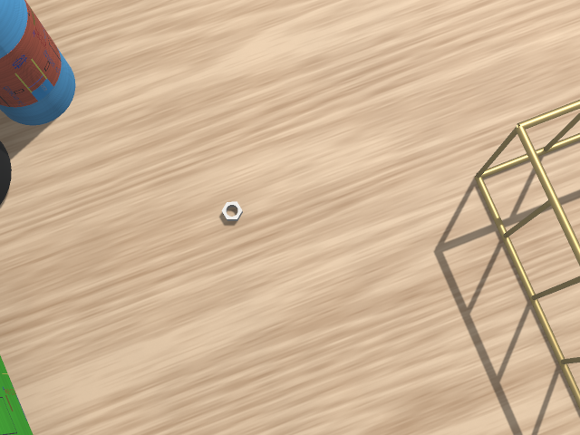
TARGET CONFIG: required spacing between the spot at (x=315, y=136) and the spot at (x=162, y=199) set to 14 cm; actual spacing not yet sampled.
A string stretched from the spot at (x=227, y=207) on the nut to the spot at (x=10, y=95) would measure 16.5 cm.
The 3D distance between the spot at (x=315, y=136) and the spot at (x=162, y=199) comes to 12.1 cm.
